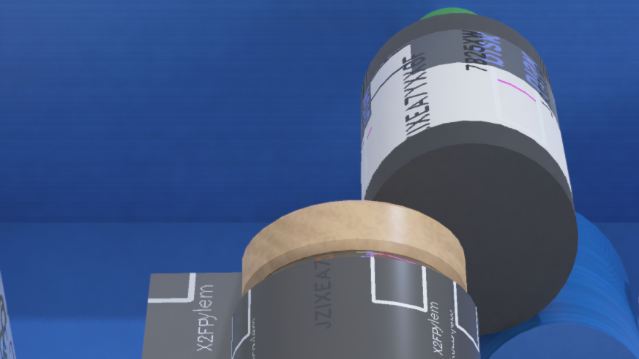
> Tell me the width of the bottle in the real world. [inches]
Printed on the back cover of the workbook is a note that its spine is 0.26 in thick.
2.3
